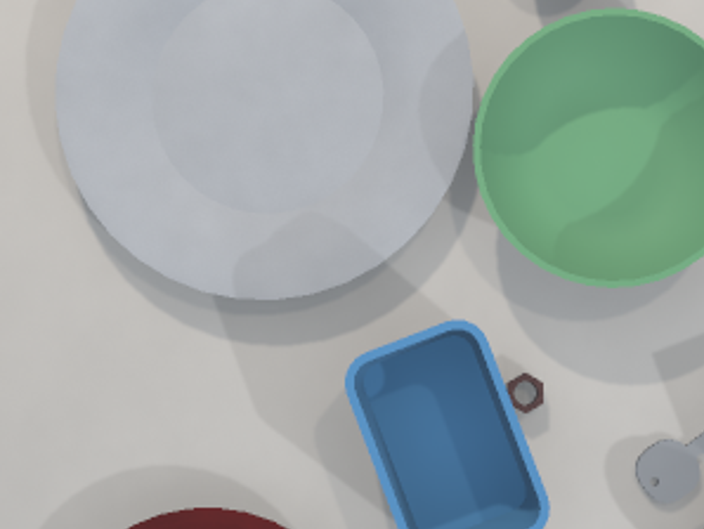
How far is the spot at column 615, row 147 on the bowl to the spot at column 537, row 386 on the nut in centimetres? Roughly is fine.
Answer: 12 cm
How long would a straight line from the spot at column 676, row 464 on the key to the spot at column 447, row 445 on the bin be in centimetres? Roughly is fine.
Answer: 10 cm
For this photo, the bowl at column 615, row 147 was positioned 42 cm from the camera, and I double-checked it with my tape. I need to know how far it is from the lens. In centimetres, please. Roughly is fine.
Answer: 42 cm
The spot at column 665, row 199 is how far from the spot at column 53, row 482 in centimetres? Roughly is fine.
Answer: 33 cm
